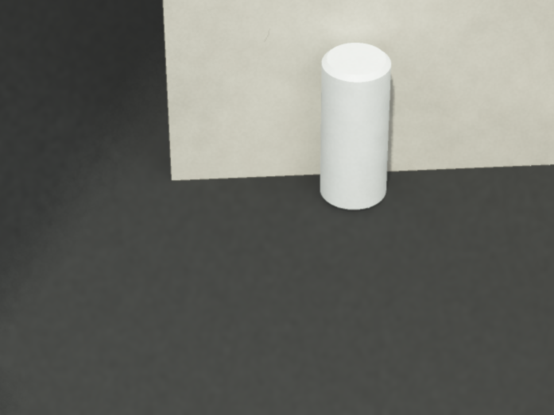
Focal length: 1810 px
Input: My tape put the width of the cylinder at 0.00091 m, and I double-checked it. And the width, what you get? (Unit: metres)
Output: I think there's been a mix-up: it looks like 0.018 m, not 0.00091 m.
